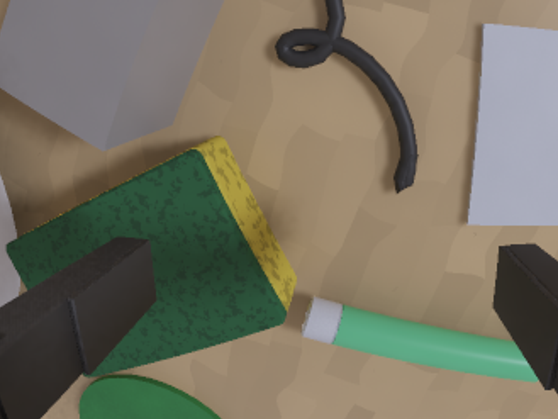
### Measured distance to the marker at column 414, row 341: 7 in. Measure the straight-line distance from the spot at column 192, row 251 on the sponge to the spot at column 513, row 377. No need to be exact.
6 in

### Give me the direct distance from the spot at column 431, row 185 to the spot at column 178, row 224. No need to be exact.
4 in

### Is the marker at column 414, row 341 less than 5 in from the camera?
no

